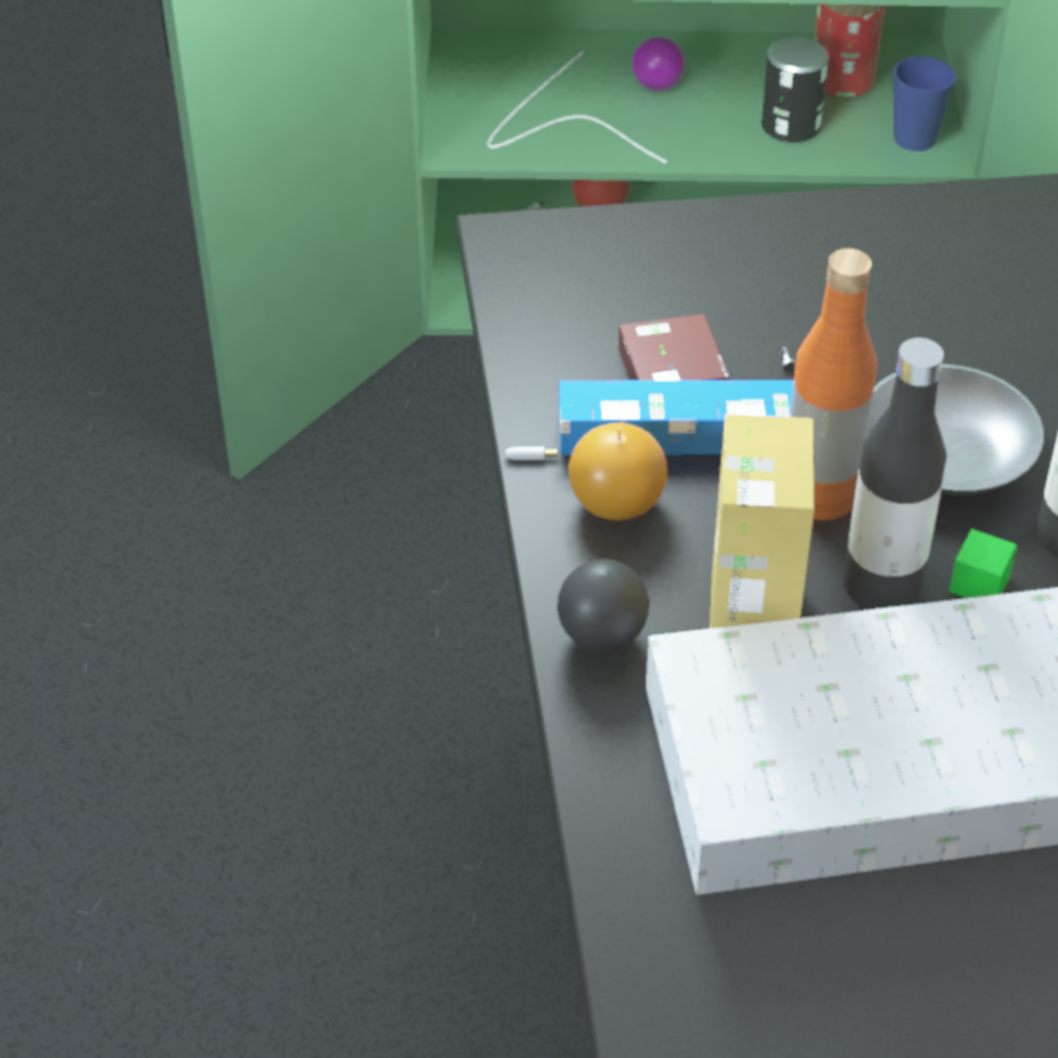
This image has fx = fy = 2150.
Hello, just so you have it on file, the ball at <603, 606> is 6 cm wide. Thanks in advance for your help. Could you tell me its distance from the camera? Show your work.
Real size = 6.0 cm (given)
Endpoints: (557, 605), (648, 605)
Apparent size = 648 - 557 = 91 px
Depth = focal length · real size / apparent size = 2150 · 6.0 / 91 = 141.8 cm
